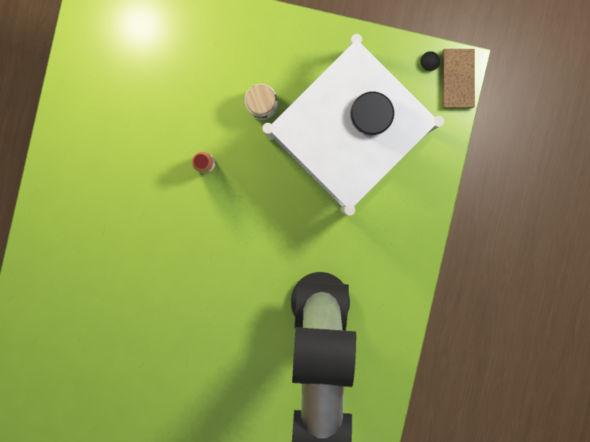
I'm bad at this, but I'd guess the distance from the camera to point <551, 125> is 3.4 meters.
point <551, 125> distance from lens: 3.36 meters
